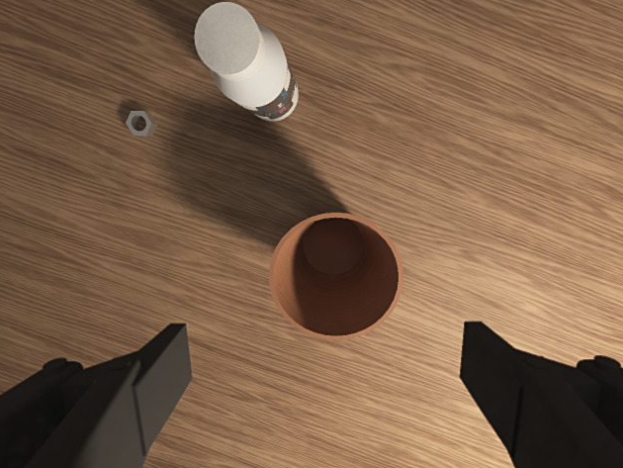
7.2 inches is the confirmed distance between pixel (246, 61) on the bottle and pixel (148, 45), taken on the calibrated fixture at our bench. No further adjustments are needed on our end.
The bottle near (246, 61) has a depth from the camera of 6.3 inches.
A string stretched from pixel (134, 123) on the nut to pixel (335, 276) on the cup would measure 8.9 inches.
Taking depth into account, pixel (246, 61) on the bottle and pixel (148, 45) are 7.2 inches apart.
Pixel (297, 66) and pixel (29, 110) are 9.7 inches apart.
